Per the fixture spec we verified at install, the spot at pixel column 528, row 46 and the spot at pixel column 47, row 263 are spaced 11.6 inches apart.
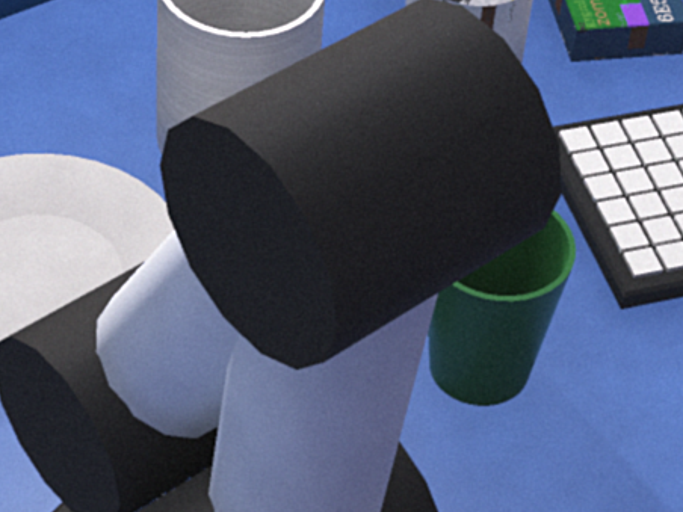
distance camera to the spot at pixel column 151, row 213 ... 41.6 inches
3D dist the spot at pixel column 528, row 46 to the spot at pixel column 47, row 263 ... 11.6 inches
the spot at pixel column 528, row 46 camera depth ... 46.3 inches
